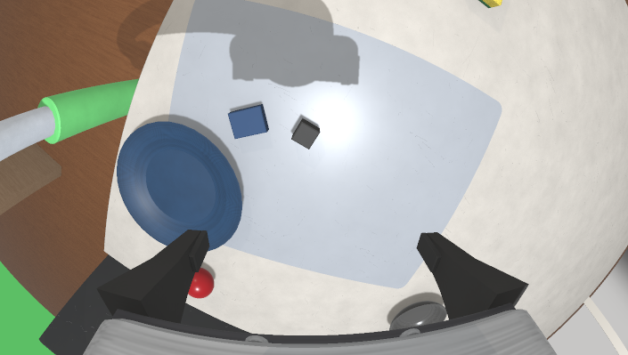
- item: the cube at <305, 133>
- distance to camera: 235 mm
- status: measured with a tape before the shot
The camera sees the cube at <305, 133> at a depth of 235 mm.
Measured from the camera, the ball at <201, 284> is 297 mm away.
